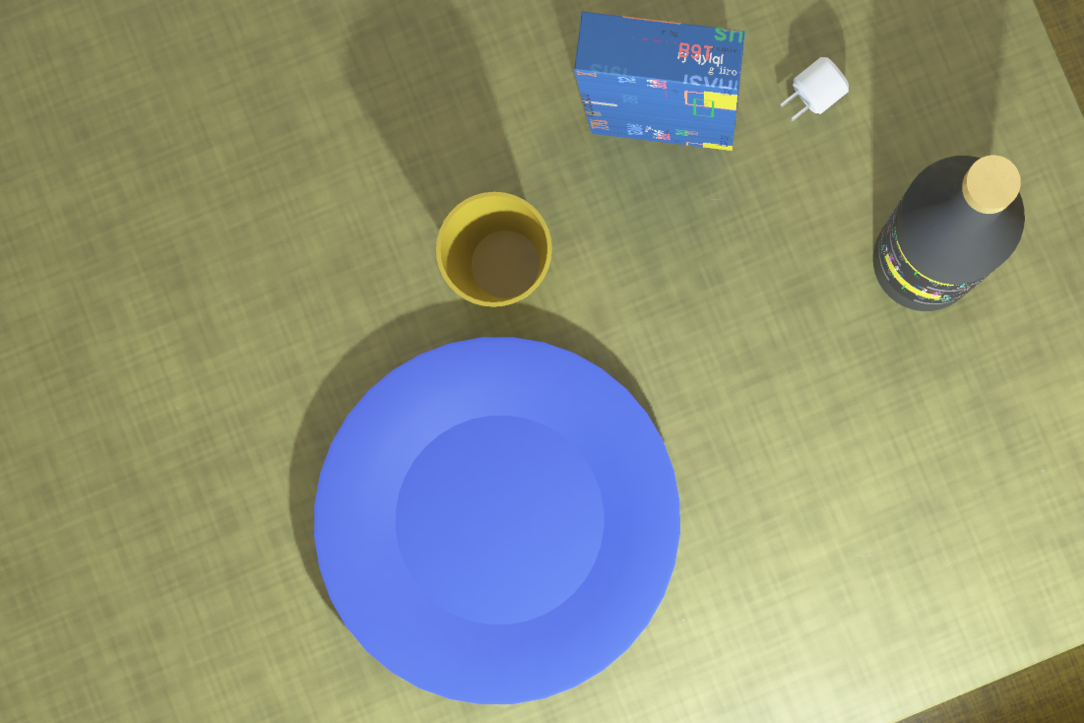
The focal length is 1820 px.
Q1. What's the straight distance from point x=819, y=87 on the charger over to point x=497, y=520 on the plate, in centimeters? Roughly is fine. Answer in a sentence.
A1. The straight-line distance between point x=819, y=87 on the charger and point x=497, y=520 on the plate is 38 cm.

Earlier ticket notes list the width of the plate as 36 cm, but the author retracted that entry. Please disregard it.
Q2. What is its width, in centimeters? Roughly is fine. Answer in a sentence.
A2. Measured across, the plate comes to 26 cm.

